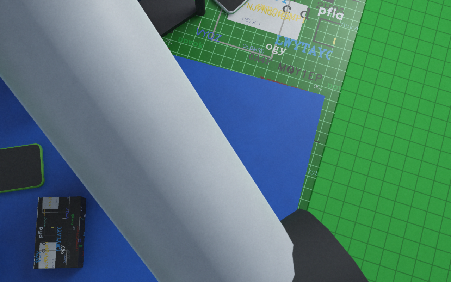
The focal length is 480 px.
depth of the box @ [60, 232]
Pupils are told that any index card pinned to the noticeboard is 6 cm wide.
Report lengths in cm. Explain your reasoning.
Physical span ≈ 6.8 cm
Opposite edges: (35, 231), (84, 233)
Span in pixels = √((84 − 35)² + (233 − 231)²) = 49 px
Depth = focal length × physical span ÷ span in pixels = 480 × 6.8 ÷ 49 = 66.6 cm
